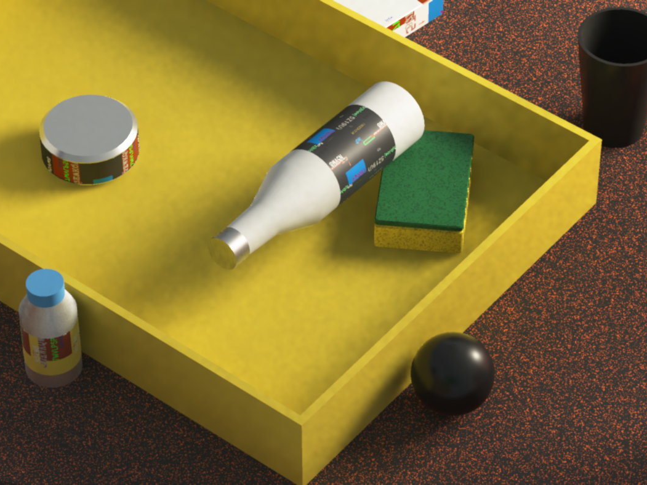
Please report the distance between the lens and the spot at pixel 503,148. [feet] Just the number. 8
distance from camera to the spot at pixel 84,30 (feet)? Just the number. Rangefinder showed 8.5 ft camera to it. 8.5
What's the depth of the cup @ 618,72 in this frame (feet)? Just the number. 7.9
